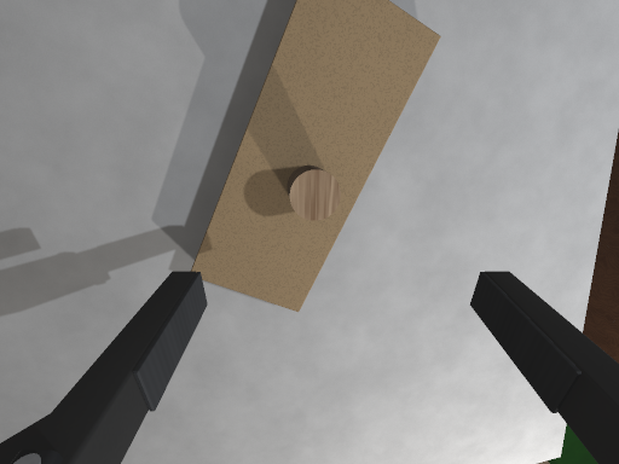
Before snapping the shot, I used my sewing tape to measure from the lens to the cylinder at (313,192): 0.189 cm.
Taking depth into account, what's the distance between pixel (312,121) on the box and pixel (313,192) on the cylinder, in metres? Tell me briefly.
Approximately 0.06 m.
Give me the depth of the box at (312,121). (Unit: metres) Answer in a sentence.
The depth is 0.21 m.
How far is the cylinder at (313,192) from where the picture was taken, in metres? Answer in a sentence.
I think there's been a mix-up: it looks like 0.189 m, not 0.189 cm.
